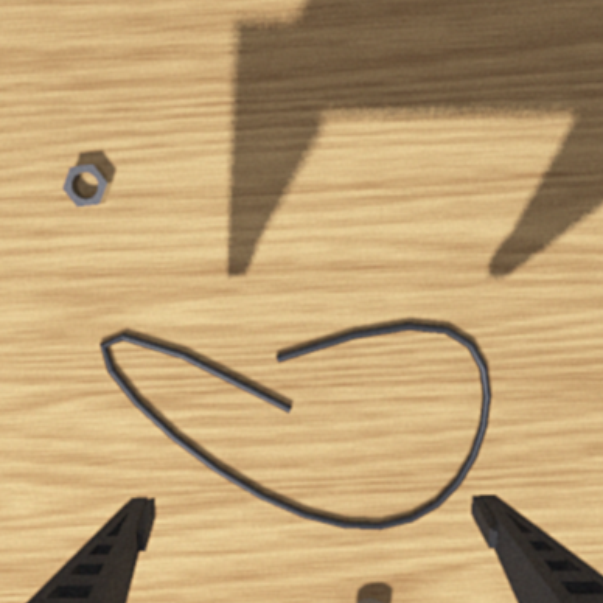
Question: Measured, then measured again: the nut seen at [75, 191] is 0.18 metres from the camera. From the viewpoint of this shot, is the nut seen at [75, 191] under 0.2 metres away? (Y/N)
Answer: Y

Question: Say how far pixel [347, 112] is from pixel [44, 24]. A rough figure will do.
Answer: 0.09 metres

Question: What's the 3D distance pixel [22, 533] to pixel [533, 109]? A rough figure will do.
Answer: 0.21 metres

